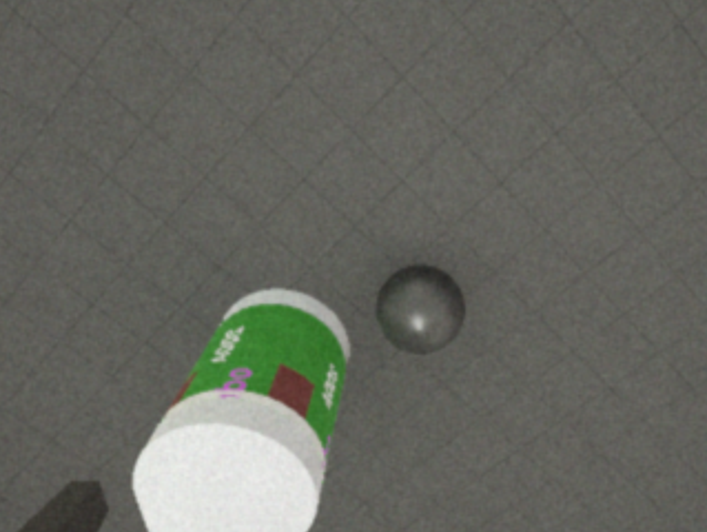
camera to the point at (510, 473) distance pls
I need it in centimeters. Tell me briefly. Estimated at 35.2 centimetres.
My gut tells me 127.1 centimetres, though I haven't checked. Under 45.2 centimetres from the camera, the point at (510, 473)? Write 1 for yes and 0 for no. 1
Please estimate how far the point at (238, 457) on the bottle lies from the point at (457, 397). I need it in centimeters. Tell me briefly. About 15.4 centimetres, straight-line.
